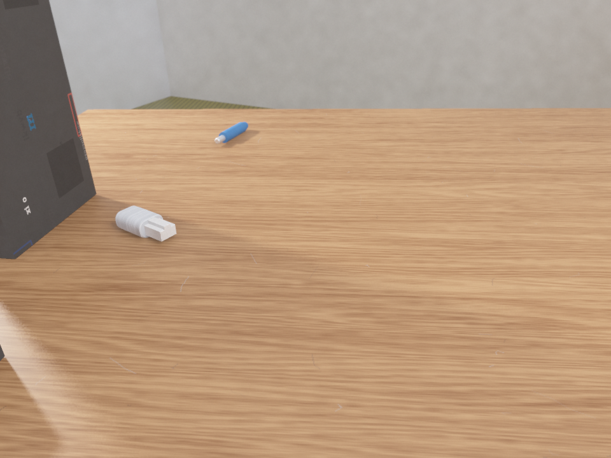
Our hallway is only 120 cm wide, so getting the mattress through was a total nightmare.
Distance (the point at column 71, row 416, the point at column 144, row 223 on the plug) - 13.7 cm
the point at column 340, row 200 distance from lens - 35 cm
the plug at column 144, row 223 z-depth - 30.5 cm
